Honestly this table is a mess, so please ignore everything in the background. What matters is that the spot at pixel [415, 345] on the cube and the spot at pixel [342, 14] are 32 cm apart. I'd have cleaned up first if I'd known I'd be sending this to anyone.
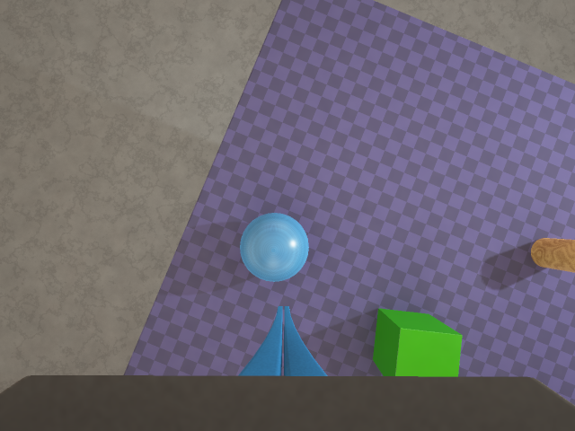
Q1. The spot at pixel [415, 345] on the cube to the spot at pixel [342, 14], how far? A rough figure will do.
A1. 32 cm

